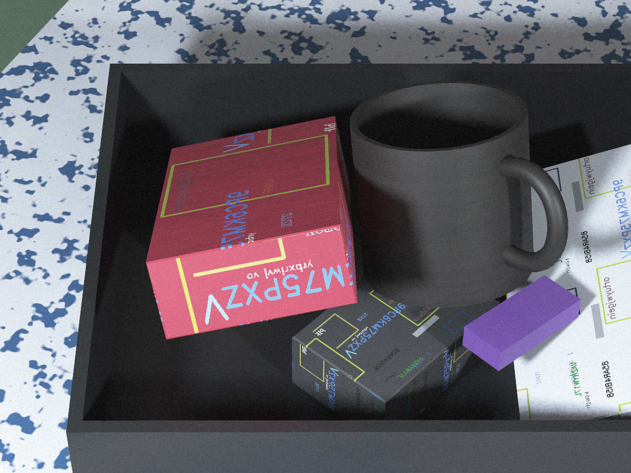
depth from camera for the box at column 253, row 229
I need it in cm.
79 cm
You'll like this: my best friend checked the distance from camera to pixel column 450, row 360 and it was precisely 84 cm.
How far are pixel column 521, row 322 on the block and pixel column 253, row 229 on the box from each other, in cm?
14 cm
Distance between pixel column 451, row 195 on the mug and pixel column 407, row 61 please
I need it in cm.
26 cm
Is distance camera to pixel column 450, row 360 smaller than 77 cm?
nope
